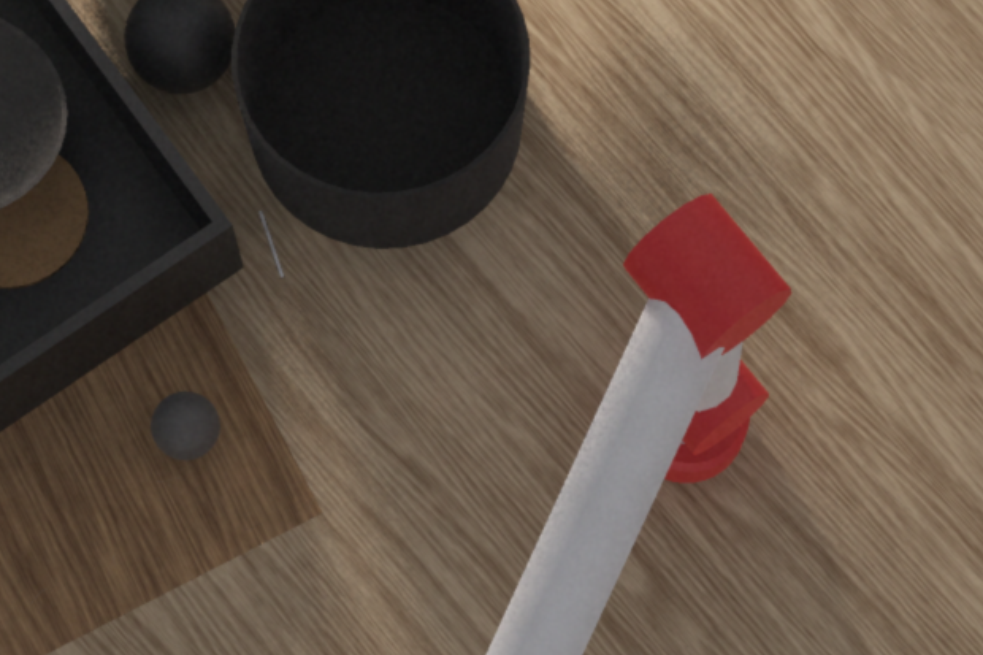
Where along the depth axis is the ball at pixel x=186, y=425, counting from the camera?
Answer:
141 centimetres
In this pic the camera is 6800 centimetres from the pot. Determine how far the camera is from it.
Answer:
6800 centimetres can't be right. It looks like about 150 centimetres.
